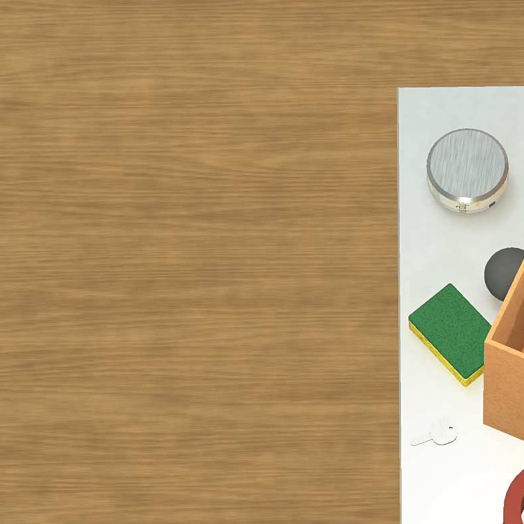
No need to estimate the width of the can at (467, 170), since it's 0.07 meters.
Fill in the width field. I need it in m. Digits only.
0.07
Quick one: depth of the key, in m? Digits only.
3.03
